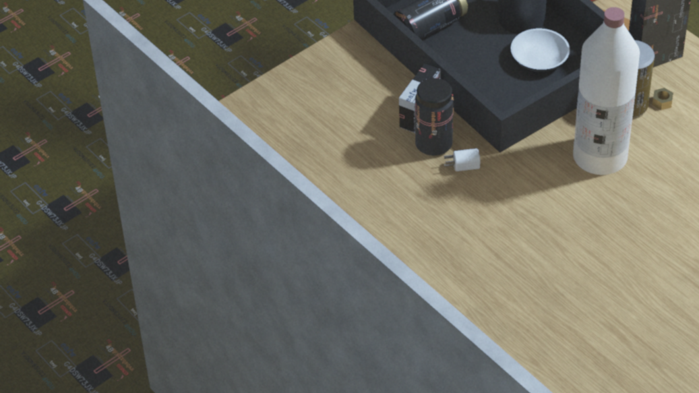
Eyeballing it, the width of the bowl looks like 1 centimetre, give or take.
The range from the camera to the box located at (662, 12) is 307 centimetres.
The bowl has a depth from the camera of 318 centimetres.
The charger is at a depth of 298 centimetres.
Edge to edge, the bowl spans 10 centimetres.
